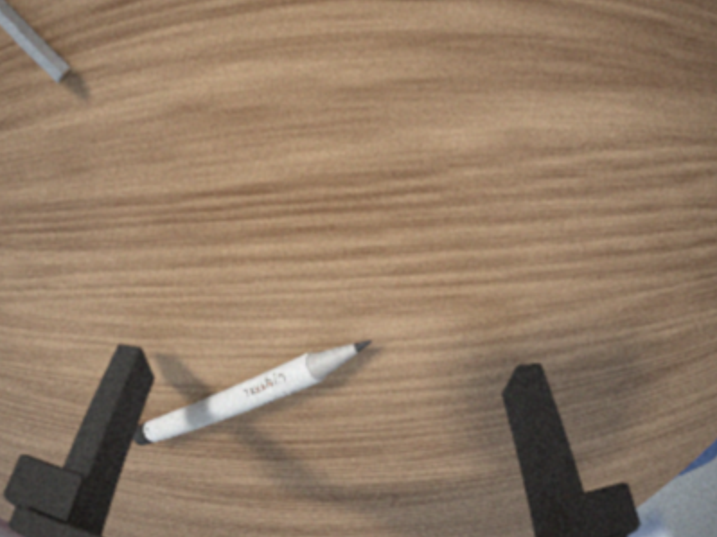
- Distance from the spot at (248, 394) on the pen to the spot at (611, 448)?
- 0.18 meters
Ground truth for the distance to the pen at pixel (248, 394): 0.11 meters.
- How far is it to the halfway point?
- 0.055 meters
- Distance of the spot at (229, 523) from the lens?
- 0.219 meters
